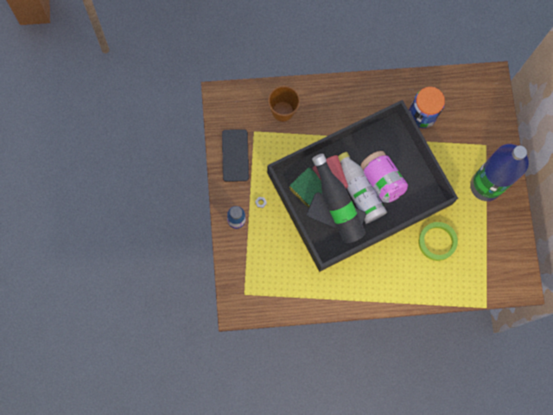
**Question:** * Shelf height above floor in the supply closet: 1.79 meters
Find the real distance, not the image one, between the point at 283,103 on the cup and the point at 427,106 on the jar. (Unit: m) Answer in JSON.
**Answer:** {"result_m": 0.39}

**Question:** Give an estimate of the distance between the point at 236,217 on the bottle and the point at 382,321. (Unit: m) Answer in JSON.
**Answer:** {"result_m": 0.99}

